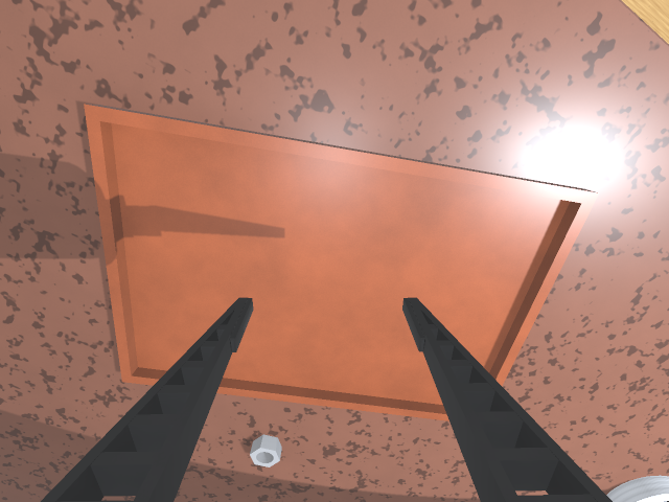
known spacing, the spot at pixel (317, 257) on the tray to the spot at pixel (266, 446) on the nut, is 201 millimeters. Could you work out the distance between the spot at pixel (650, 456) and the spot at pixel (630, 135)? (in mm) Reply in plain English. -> Straight line: 337 millimeters.
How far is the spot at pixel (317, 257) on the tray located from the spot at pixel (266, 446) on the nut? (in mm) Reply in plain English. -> It's 201 millimeters.
